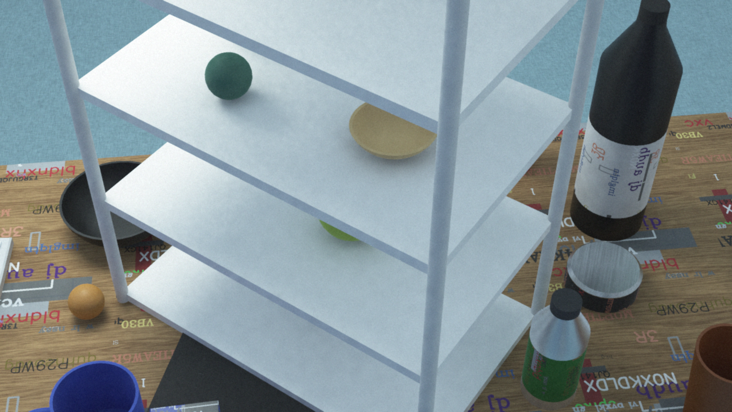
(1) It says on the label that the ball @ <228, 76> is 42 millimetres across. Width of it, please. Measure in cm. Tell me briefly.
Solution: The stated value is 4.2 centimetres.
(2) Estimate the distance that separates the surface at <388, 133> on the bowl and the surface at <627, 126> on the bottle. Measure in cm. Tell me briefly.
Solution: Straight line: 33.7 centimetres.
